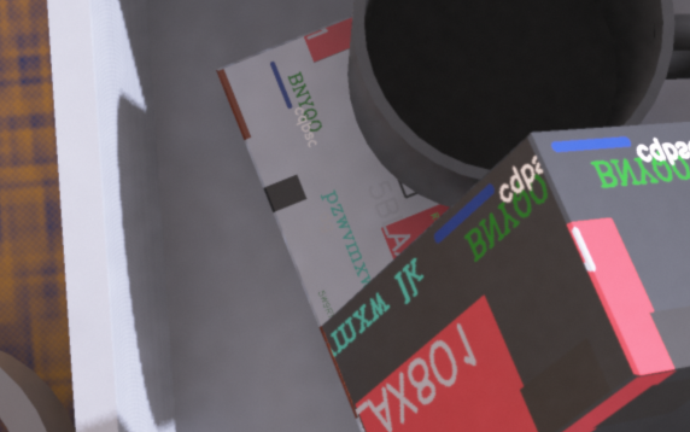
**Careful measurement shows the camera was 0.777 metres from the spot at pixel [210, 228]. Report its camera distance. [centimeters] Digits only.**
77.7

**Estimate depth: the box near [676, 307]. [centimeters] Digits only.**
53.4

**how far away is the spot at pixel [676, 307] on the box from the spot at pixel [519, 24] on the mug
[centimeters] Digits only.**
21.5

